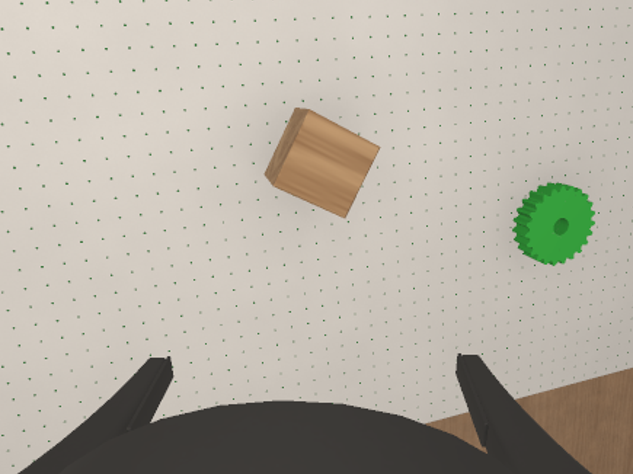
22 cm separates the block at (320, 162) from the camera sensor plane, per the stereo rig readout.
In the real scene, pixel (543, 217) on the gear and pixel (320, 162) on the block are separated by 15.3 cm, point to point.
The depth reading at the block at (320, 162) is 22 cm.
